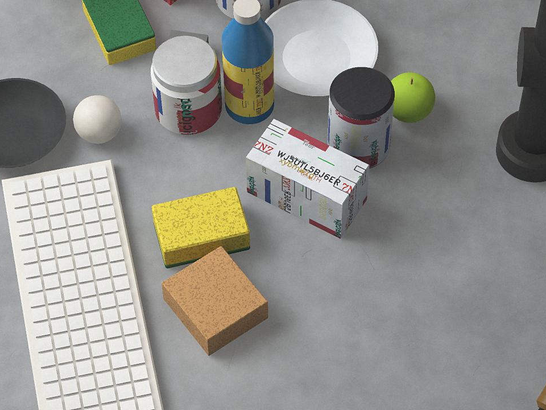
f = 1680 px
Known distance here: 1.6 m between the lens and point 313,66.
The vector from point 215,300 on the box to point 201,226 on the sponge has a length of 0.07 m.
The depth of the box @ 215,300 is 1.43 m.
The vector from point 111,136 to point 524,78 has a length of 0.38 m.
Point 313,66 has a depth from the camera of 1.6 m.
